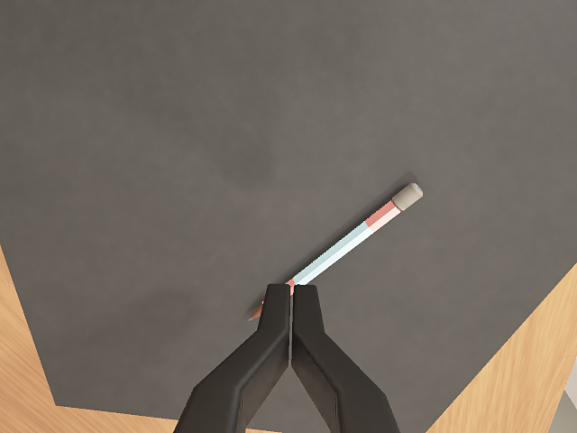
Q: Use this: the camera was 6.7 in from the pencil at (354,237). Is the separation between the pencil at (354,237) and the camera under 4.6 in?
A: Nope.
